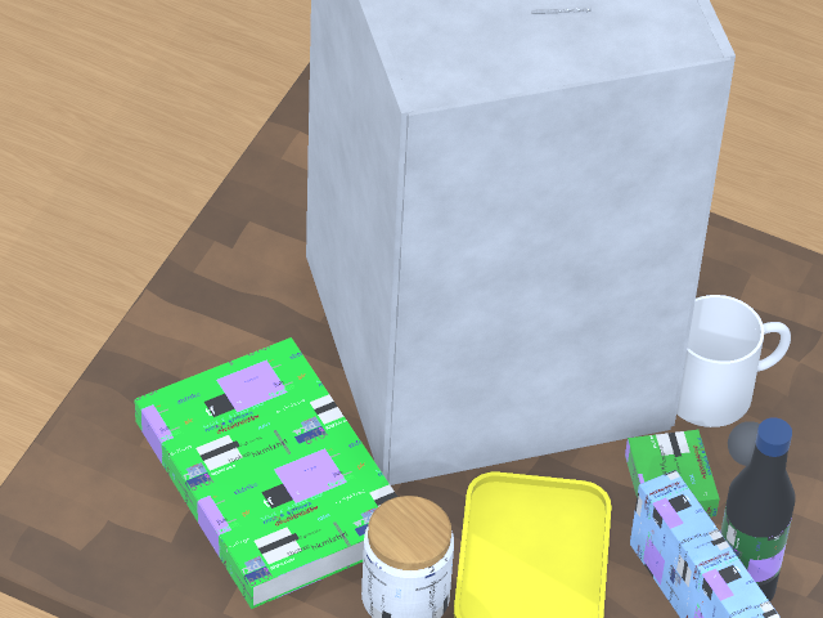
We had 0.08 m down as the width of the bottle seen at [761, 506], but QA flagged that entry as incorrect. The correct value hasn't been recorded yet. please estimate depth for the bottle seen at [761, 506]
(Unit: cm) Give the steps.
Real span ≈ 5.9 cm
Endpoints: (726, 500), (792, 513)
Span in pixels = √((792 - 726)² + (513 - 500)²) = 67 px
Focal length ≈ 3150 px
Distance = focal length · real span / span in pixels = 3150 · 5.9 / 67 = 277.4 cm
